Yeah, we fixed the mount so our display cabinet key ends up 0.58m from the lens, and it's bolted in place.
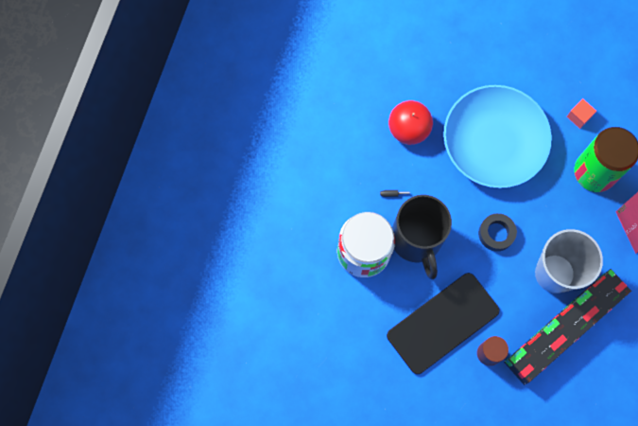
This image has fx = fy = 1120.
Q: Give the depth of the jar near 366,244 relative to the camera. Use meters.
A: 1.57
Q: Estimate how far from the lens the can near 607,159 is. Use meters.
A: 1.58
